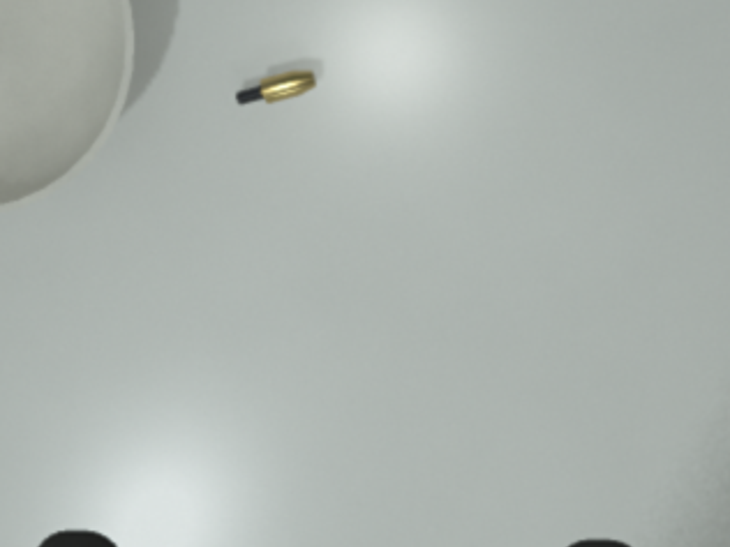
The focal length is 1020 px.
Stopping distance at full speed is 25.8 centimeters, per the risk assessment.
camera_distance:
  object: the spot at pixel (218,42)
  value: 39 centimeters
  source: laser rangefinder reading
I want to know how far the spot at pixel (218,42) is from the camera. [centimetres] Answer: 39 centimeters
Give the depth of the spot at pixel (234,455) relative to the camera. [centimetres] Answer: 42.9 centimeters
